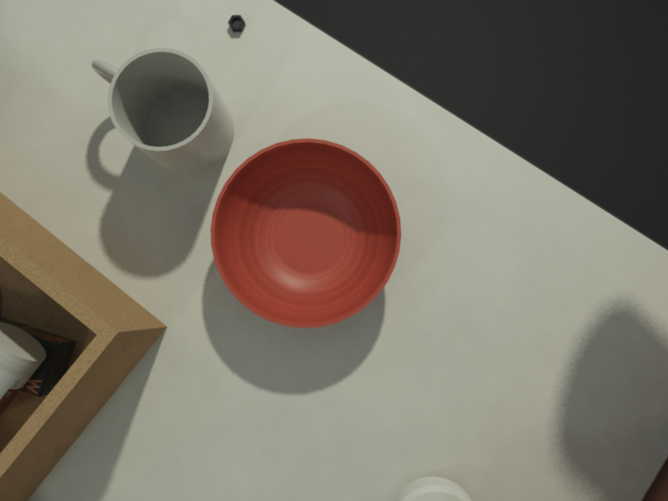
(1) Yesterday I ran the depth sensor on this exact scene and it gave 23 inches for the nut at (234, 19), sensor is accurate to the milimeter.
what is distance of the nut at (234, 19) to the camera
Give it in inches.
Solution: 23 inches
